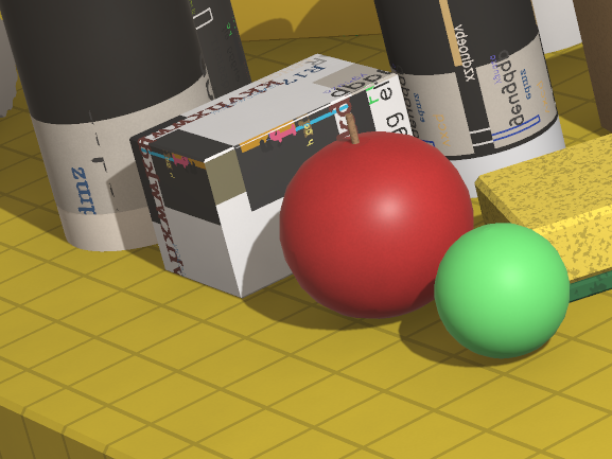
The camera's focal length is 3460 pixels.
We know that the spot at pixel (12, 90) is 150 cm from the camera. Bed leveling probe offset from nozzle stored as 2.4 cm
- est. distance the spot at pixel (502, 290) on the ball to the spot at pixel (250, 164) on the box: 15.3 cm
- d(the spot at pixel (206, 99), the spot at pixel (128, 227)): 5.7 cm
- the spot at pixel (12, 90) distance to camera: 150 cm
